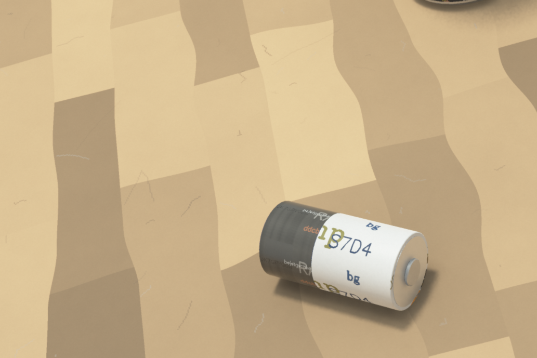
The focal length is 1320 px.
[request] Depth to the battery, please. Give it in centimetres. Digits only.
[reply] 42.1
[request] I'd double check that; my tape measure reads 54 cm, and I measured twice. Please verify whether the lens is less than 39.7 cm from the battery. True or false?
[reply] false
